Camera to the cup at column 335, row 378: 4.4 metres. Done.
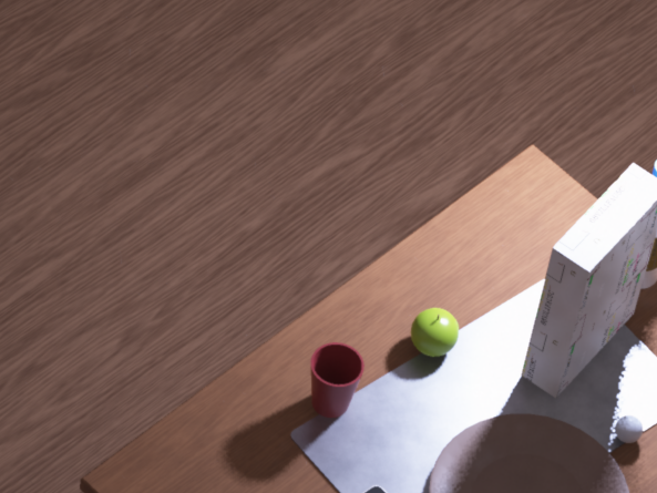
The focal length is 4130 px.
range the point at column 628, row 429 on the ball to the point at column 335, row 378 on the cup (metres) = 0.3
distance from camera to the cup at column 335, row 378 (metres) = 4.4
